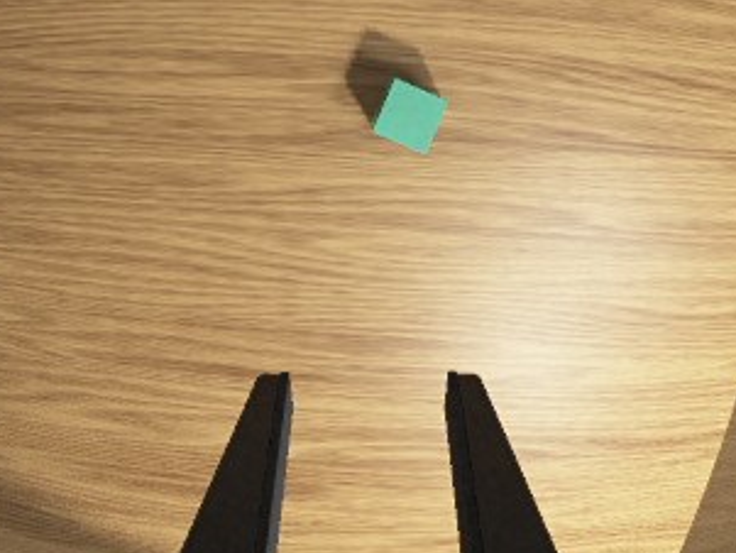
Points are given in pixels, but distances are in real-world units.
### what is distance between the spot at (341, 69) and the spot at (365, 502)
roughly 31.2 centimeters

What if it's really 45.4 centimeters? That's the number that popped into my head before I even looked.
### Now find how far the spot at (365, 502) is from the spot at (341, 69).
roughly 31.2 centimeters

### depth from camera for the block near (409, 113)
roughly 34.3 centimeters

